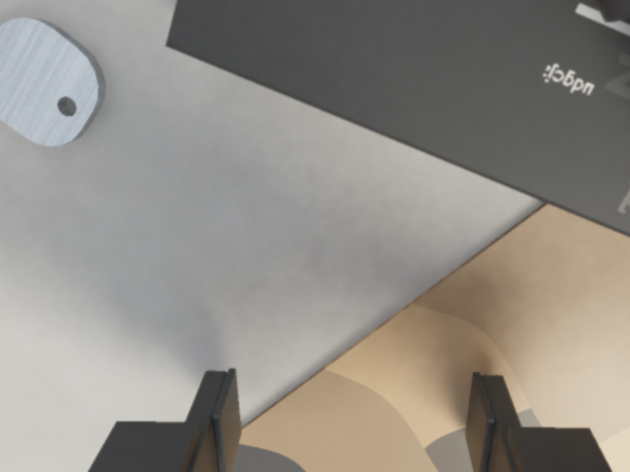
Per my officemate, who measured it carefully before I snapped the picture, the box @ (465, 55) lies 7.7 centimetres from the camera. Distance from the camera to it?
7.7 centimetres

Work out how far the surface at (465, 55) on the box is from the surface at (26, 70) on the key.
8.6 centimetres

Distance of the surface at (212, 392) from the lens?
11.4 centimetres

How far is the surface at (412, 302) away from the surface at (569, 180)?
4.7 centimetres

